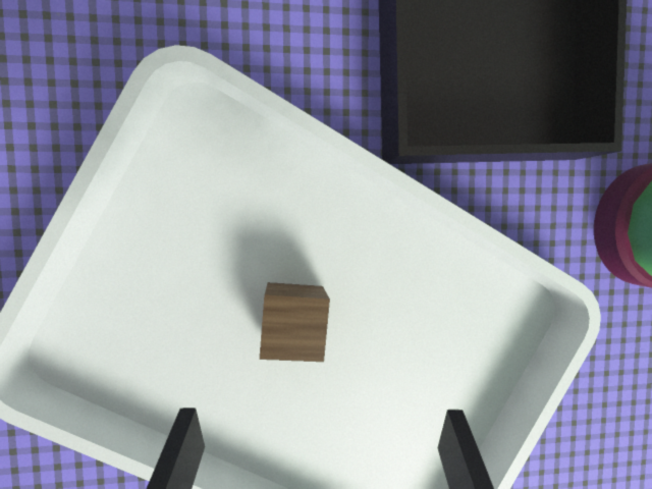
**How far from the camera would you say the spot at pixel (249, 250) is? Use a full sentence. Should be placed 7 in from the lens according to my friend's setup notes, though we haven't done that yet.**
Seen from the camera, the spot at pixel (249, 250) lies at a depth of 9 in.

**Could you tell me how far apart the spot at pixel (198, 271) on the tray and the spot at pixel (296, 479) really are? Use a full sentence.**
The 3D distance between the spot at pixel (198, 271) on the tray and the spot at pixel (296, 479) comes to 6 in.

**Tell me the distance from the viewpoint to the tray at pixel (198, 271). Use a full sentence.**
The distance between the lens and the tray at pixel (198, 271) is 9 in.

